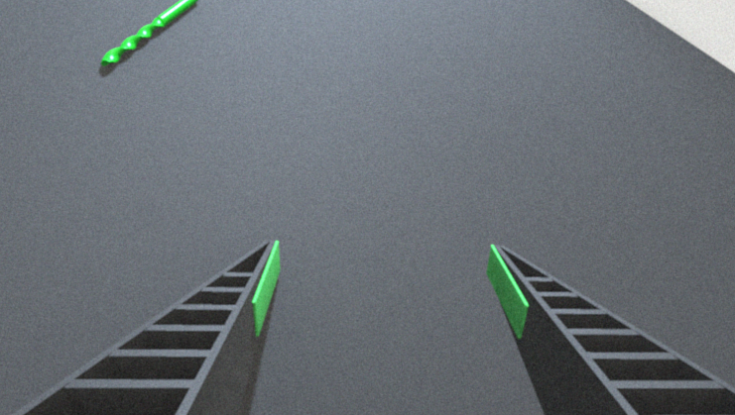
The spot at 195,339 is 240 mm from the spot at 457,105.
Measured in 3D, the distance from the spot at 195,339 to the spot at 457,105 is 240 mm.
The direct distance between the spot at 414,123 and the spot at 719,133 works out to 503 mm.
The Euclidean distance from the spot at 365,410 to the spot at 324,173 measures 105 mm.
